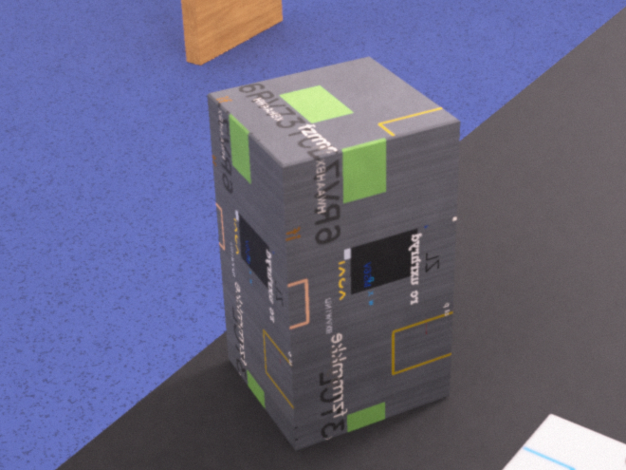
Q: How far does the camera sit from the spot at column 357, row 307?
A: roughly 47.5 cm
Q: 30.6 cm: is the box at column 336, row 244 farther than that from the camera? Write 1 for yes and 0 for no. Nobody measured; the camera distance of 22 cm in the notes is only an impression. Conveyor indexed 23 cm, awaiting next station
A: 1
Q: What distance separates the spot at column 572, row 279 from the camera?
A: roughly 60.1 cm
